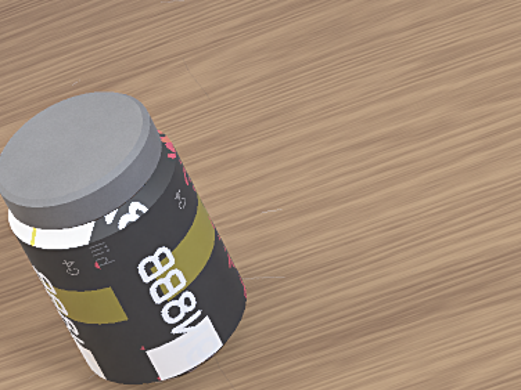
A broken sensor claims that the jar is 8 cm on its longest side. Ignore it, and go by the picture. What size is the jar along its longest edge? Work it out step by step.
Distance from the camera ~ 119.2 cm
Edge pixels: (49, 106), (191, 371)
Size in the image = sqrt((191 - 49)**2 + (371 - 106)**2) = 301 px
Focal length ~ 3270 px
Actual size = distance from the camera * size in the image / focal length = 119.2 * 301 / 3270 = 11.0 cm
